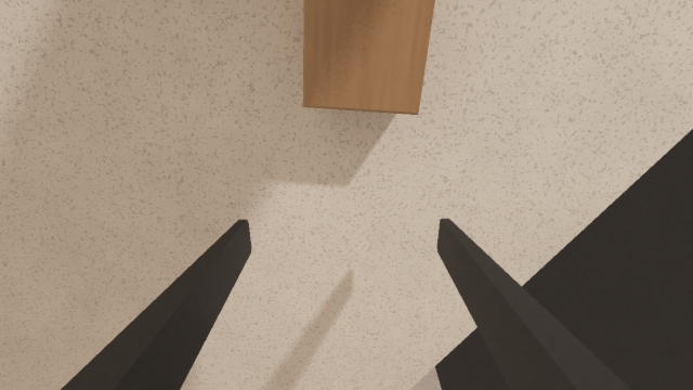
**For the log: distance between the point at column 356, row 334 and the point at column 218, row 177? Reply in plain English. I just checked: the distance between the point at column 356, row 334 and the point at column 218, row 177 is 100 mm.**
Measured point to point, the point at column 356, row 334 and the point at column 218, row 177 are 100 mm apart.

